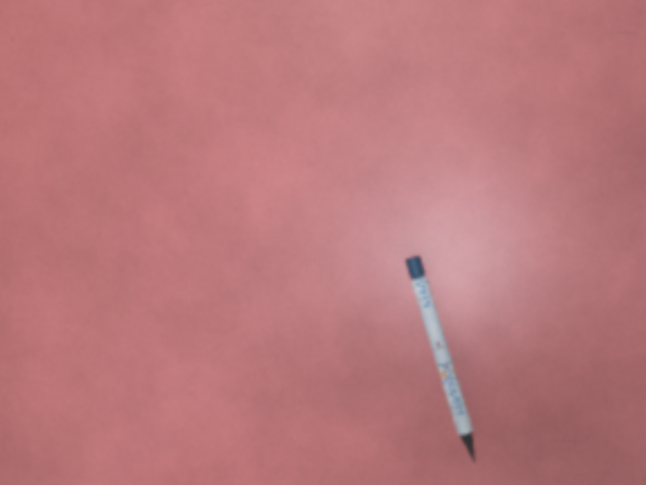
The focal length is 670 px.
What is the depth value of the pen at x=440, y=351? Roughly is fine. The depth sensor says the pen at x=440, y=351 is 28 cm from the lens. 28 cm.
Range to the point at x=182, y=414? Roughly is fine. That's 32 cm.
